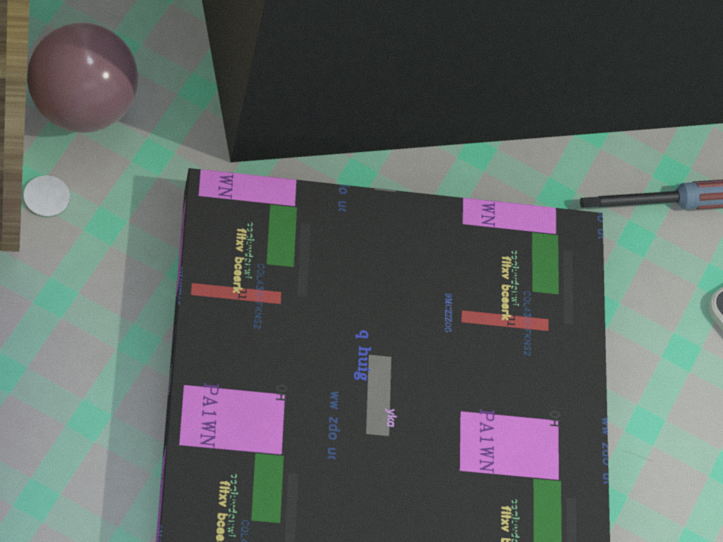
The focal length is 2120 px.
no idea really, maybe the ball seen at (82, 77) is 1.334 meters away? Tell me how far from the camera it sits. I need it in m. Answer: Approx. 1.063 meters
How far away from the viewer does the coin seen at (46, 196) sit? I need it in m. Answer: Approx. 1.087 meters
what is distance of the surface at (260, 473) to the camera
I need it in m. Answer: Approx. 1.011 meters
